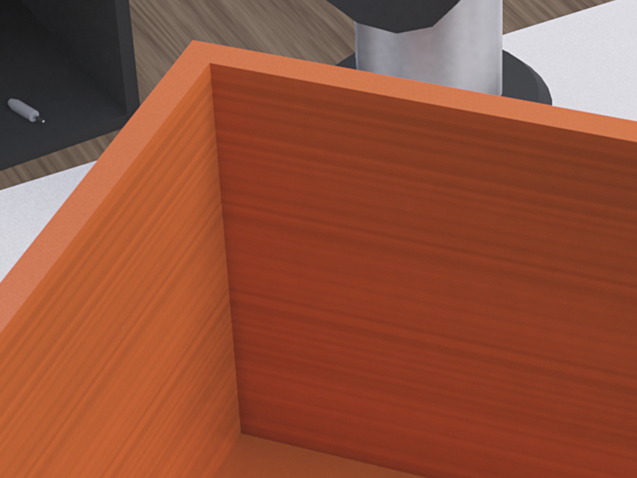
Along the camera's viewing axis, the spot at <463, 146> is 55cm out.
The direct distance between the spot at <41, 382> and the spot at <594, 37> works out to 32.9cm.
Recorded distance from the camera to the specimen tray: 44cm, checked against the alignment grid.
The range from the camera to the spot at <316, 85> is 55.6cm.
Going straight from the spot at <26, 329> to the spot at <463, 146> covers 11.5cm.
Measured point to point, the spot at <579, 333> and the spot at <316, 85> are 8.6cm apart.
